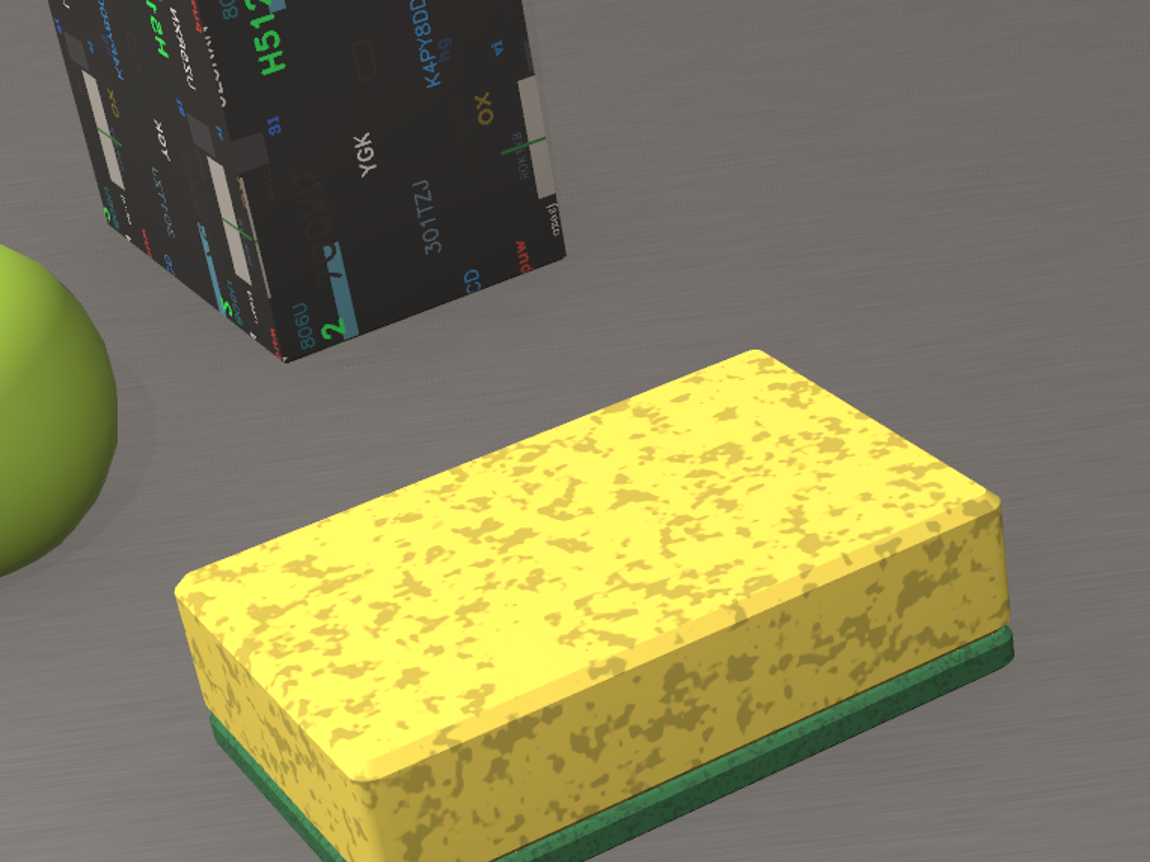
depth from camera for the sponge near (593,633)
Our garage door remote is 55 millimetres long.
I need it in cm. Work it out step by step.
Physical size ≈ 11.9 cm
Edges: (248, 777), (979, 485)
Size in the image = √((979 − 248)² + (777 − 485)²) = 787 px
Focal length ≈ 2850 px
Depth = focal length × physical size / size in the image = 2850 × 11.9 / 787 = 43.1 cm
